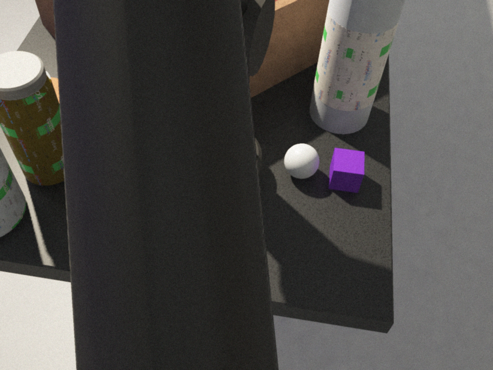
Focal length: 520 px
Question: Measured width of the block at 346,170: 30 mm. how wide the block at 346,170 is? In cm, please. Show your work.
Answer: Real size ≈ 3.0 cm (your figure)
There's nothing to calculate: the width is 3.0 cm.
